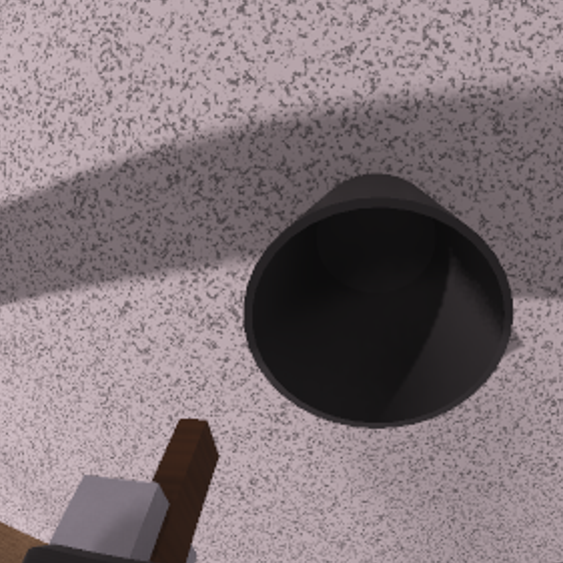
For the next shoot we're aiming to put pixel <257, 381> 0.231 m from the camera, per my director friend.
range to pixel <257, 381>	0.271 m
